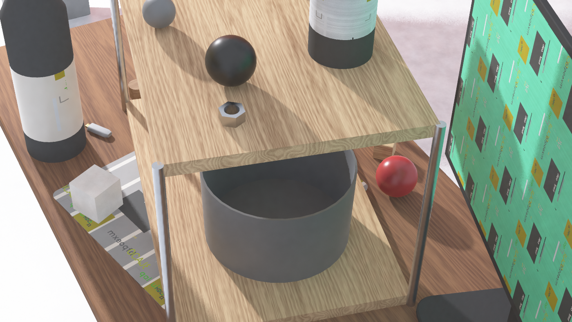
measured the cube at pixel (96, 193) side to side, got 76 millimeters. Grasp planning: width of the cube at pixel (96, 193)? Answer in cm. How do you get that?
Real span ≈ 7.6 cm (from the question)
No estimate is needed, so the answer is 7.6 cm.
